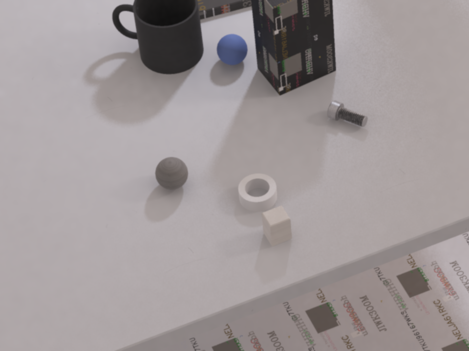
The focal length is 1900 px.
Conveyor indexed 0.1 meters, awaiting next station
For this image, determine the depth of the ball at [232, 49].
Around 2.6 meters
